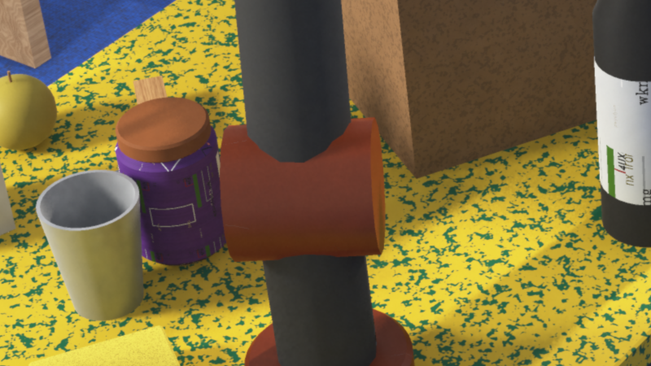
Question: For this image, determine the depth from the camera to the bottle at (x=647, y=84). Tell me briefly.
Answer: I'd estimate 1.59 metres.

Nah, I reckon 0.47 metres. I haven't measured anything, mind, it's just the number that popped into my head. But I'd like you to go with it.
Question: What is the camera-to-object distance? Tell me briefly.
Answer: About 1.59 metres.

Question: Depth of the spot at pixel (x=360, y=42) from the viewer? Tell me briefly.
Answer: The depth is 1.81 metres.

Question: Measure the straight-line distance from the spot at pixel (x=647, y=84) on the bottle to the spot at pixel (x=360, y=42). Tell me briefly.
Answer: My estimate is 0.3 metres.

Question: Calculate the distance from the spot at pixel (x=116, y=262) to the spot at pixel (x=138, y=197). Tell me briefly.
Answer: I get 0.05 metres.

